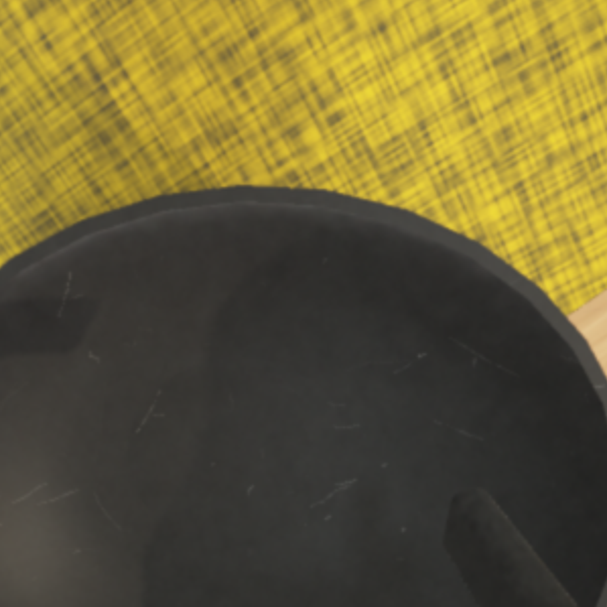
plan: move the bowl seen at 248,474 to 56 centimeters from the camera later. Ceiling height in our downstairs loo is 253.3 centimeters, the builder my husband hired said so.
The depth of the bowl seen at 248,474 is 17.8 centimeters.
